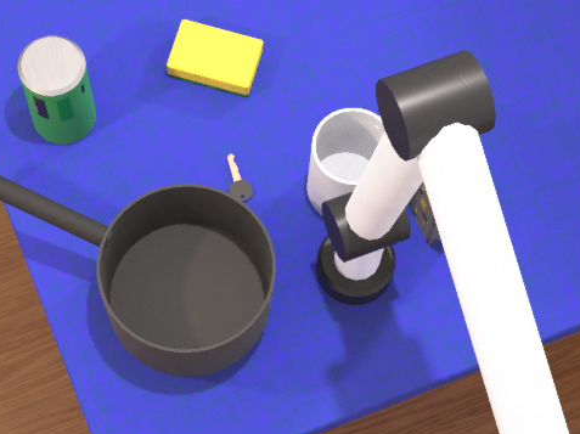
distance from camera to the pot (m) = 1.49
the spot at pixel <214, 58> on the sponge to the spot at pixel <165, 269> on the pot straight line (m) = 0.23
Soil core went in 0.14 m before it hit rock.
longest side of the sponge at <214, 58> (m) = 0.09
